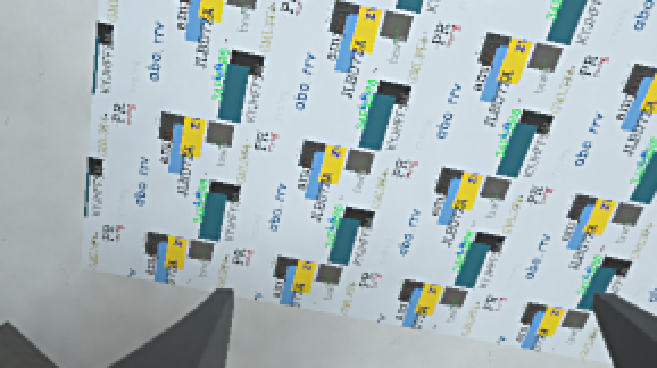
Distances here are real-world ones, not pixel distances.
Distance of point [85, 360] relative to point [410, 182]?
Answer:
20.3 centimetres.
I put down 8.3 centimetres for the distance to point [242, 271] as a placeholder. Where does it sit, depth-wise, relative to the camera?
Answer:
31.7 centimetres.
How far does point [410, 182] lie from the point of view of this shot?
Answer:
29.3 centimetres.
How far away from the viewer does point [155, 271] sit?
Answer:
31.7 centimetres.
